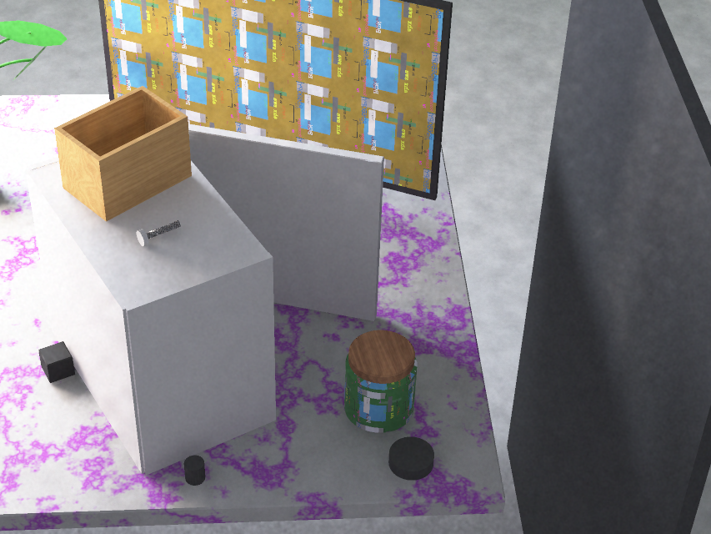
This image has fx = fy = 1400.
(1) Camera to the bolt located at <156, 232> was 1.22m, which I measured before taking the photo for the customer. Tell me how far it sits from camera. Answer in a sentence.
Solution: The bolt located at <156, 232> has a depth from the camera of 1.22m.
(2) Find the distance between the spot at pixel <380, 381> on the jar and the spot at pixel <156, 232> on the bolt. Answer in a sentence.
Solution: Measured in 3D, the distance from the spot at pixel <380, 381> on the jar to the spot at pixel <156, 232> on the bolt is 0.25m.
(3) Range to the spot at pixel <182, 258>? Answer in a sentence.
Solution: The z-distance from the camera to the spot at pixel <182, 258> is 1.21m.
